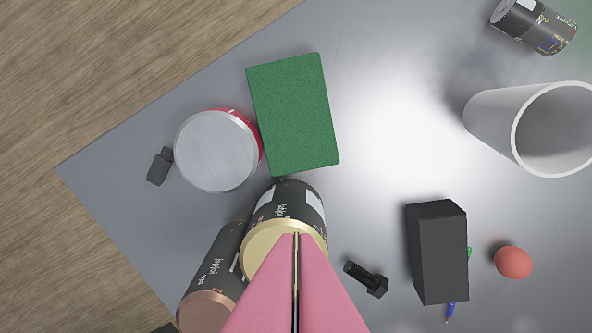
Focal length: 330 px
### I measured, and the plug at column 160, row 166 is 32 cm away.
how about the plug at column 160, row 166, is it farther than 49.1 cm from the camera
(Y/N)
N.

